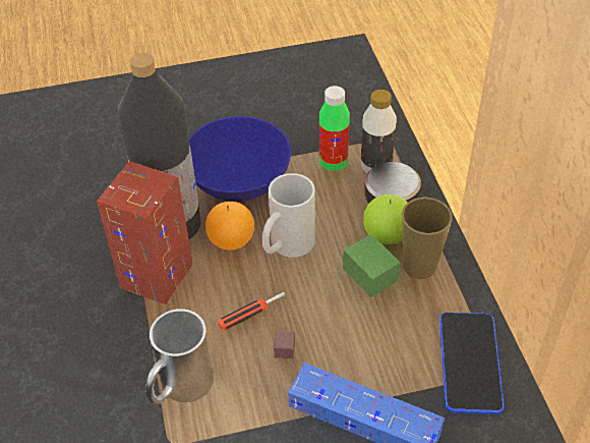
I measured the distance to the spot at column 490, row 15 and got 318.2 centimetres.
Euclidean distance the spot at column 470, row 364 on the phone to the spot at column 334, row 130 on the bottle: 41.7 centimetres
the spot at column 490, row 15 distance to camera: 318.2 centimetres
